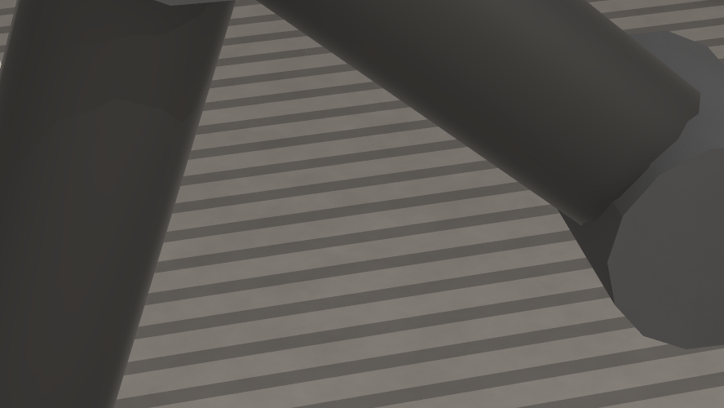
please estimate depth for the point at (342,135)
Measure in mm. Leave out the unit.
2280

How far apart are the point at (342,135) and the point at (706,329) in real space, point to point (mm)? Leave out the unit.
1675

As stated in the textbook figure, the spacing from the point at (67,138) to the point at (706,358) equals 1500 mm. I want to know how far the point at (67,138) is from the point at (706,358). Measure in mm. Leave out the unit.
1500

